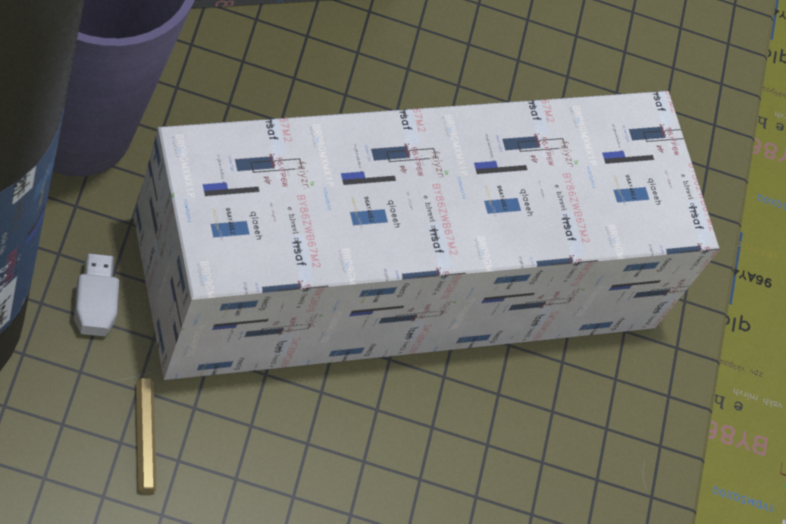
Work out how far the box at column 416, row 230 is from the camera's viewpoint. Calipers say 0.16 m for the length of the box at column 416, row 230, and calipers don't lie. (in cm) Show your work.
True span: about 16.0 cm, as given
Opposite edges: (141, 255), (702, 196)
Span in pixels = sqrt((702 - 141)^2 + (255 - 196)^2) = 564 px
Focal length: about 2010 px
Depth = focal length * true span / span in pixels = 2010 * 16.0 / 564 = 57.0 cm
